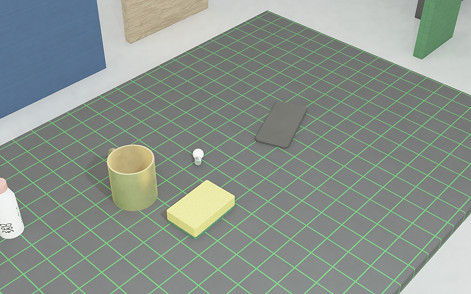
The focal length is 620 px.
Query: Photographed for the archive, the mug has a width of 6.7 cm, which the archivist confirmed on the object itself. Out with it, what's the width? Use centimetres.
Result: 6.7
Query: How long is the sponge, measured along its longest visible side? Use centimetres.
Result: 9.2
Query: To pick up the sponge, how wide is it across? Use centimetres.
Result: 6.2
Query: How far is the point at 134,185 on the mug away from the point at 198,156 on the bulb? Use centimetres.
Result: 14.7
